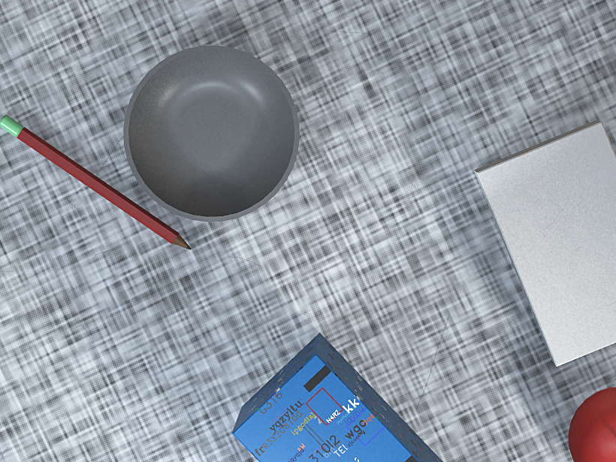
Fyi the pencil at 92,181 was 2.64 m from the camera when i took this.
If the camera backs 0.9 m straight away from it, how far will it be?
Going by the figure you gave, it's 3.54 m.
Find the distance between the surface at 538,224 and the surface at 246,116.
I get 0.21 m.
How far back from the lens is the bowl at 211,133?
The camera is 2.64 m from the bowl at 211,133.
